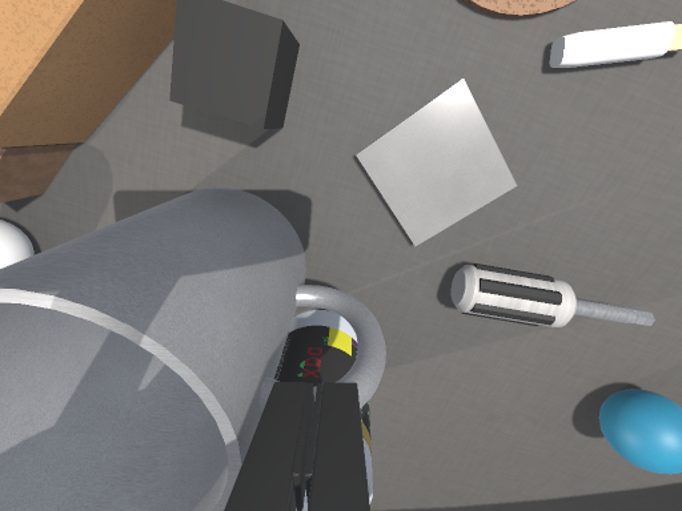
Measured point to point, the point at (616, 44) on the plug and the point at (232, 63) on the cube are 13.7 centimeters apart.
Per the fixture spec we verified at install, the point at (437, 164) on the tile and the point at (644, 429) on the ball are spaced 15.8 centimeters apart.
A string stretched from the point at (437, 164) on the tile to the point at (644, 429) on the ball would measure 15.8 centimeters.
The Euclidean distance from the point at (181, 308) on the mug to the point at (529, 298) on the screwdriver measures 13.2 centimeters.
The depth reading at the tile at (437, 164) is 13.3 centimeters.
